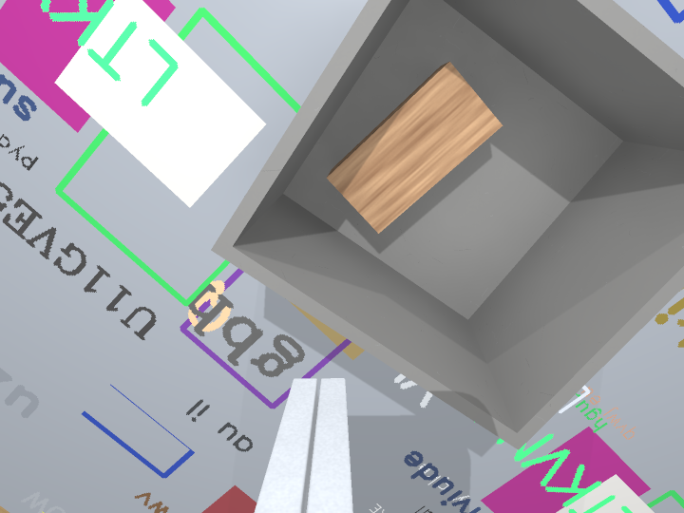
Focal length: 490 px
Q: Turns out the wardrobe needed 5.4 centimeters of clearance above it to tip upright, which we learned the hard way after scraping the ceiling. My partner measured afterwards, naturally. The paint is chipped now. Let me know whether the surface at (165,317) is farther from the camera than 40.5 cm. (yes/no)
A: no
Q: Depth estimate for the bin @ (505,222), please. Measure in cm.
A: 22.7 cm
